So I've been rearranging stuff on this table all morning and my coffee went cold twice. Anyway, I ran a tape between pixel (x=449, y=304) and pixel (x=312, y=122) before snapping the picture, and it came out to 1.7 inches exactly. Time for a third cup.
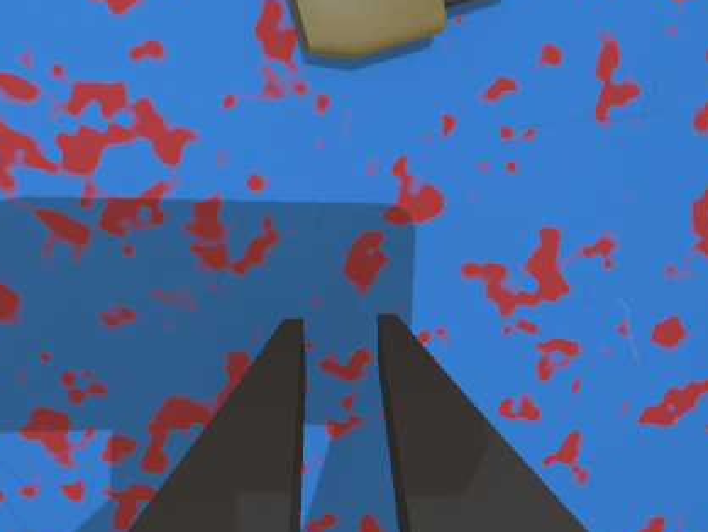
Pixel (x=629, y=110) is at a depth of 5.4 inches.
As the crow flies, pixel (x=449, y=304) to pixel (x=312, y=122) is 1.7 inches.
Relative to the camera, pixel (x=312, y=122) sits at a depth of 4.9 inches.
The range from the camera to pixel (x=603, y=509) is 6.1 inches.
